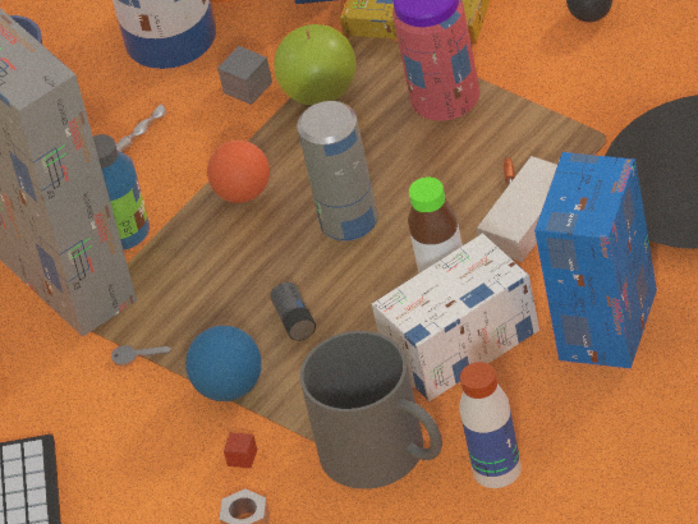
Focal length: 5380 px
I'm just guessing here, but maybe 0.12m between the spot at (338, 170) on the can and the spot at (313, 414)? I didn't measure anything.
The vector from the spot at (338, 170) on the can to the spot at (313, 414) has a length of 0.27m.
